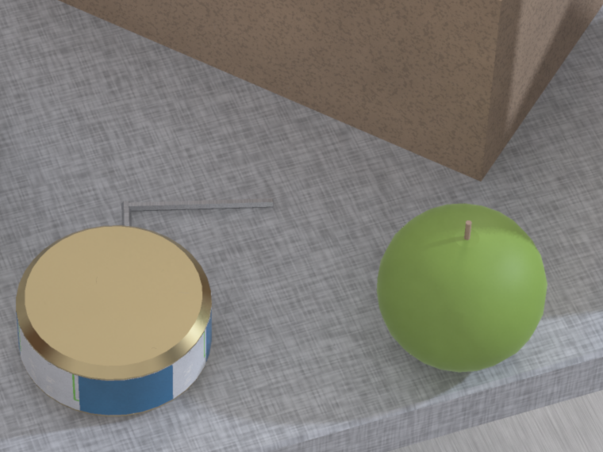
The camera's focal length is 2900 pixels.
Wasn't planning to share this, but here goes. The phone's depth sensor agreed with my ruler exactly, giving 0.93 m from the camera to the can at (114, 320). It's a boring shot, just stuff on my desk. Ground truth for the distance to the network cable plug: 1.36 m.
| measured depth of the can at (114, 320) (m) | 0.93 |
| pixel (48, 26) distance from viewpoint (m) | 1.05 |
